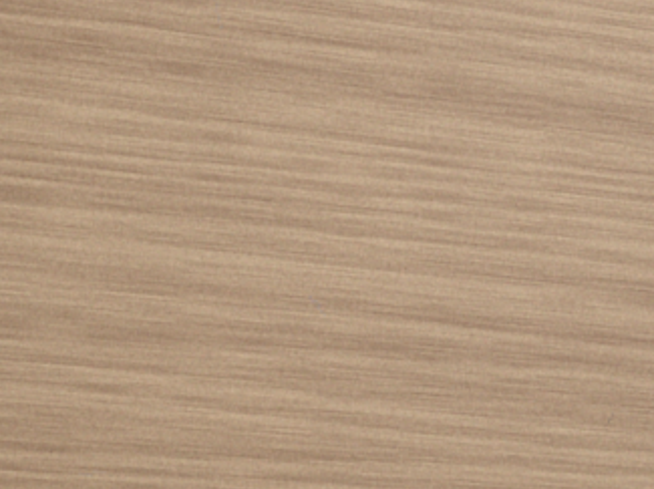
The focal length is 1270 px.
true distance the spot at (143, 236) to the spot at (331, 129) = 0.032 meters.
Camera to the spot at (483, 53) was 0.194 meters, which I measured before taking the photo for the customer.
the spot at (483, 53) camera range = 0.194 meters.
